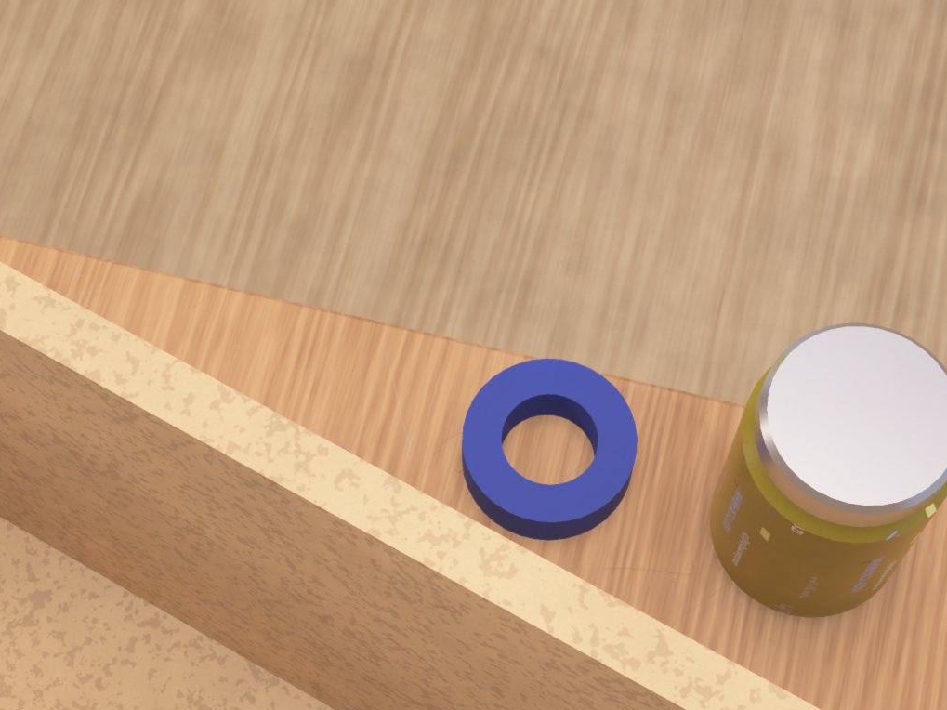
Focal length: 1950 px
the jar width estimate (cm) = 6.2
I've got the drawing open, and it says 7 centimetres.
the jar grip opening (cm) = 7
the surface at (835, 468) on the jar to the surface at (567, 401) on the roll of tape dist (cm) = 14.3
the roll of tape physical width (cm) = 6.5
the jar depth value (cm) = 61.9
